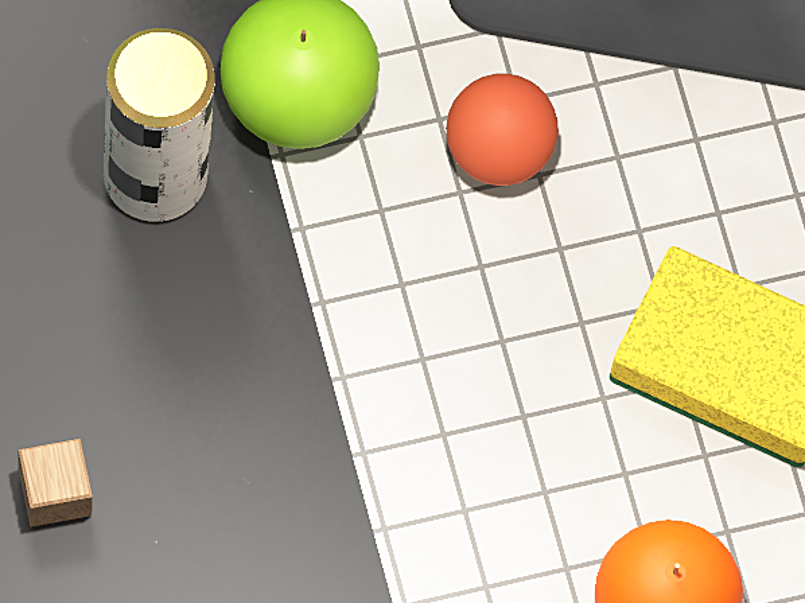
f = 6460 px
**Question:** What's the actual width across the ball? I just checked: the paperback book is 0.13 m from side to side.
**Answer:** about 0.06 m

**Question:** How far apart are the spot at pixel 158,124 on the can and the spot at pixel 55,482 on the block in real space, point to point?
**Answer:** about 0.19 m

